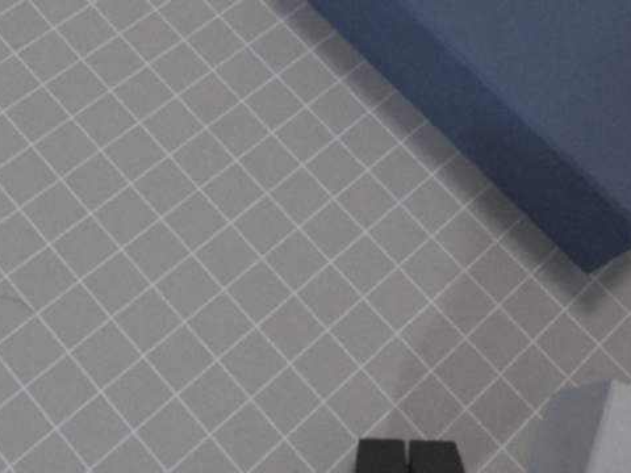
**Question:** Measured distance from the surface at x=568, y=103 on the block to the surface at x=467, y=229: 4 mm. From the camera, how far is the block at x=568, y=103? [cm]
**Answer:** 14.8 cm

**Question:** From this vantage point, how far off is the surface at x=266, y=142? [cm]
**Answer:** 17.6 cm

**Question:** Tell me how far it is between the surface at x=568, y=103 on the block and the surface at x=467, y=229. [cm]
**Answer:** About 4 cm, going by the photo. Is 4 mm a typo?

